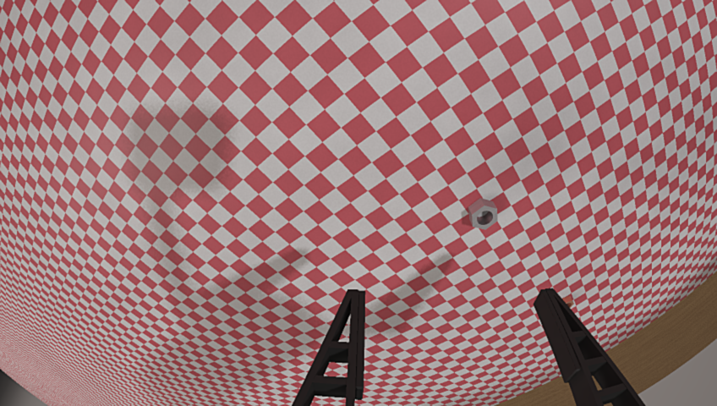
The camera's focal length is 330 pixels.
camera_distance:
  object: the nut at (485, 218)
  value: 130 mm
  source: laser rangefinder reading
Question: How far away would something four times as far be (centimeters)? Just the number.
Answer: 52

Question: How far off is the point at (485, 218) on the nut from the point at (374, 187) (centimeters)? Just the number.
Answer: 4.8

